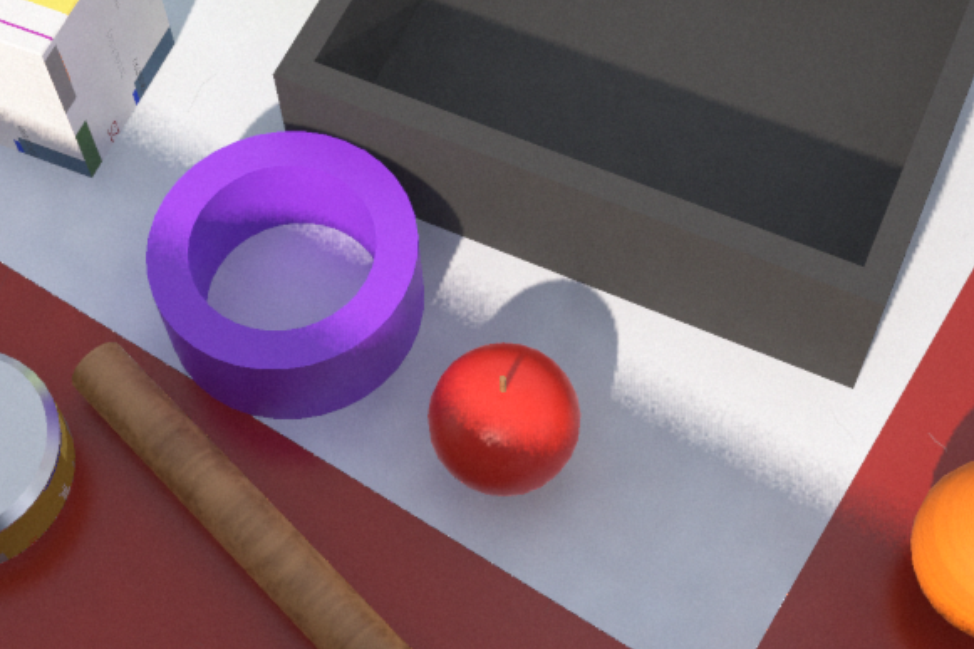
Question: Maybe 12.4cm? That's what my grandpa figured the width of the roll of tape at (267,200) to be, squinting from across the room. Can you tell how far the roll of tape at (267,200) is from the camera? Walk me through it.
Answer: Physical span ≈ 10.6 cm
Endpoints: (153, 294), (419, 256)
Span in the image = √((419 − 153)² + (294 − 256)²) = 269 px
Focal length ≈ 1760 px
Depth = focal length × physical span / span in the image = 1760 × 10.6 / 269 = 69.4 cm
